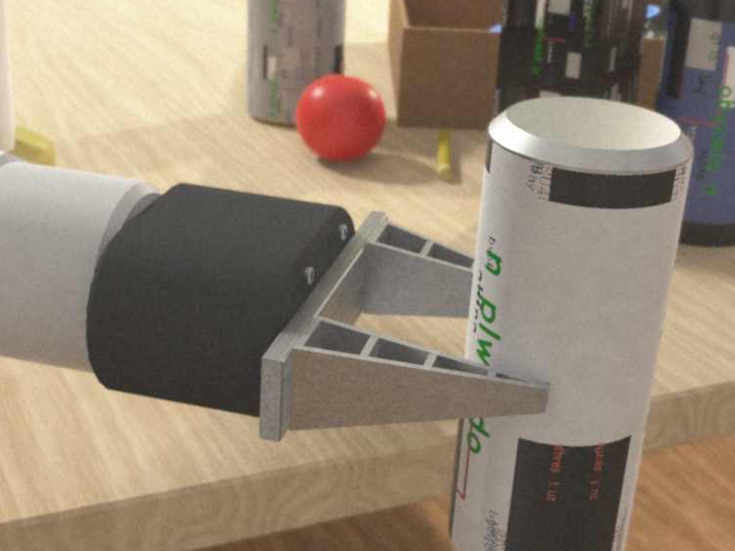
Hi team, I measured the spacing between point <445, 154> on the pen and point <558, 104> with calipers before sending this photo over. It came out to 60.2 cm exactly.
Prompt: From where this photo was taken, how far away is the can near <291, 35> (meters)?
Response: 1.044 m.

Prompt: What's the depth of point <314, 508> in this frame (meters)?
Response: Depth: 0.589 m.

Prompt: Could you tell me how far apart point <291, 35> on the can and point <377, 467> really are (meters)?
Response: It comes to 0.534 m.

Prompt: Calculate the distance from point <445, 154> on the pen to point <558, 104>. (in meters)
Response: Straight line: 0.602 m.

